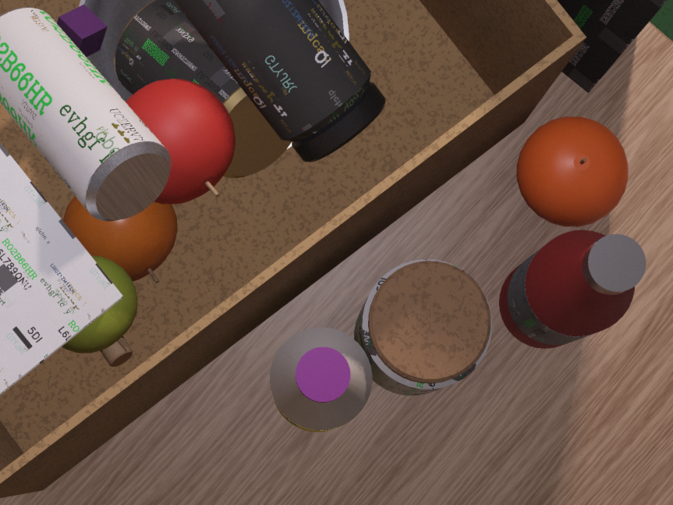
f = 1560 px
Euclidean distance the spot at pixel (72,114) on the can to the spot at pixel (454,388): 0.338 m
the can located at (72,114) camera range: 0.82 m
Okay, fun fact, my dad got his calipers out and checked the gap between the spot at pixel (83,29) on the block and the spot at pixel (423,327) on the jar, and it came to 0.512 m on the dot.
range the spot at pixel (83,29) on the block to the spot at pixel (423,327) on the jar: 0.512 m
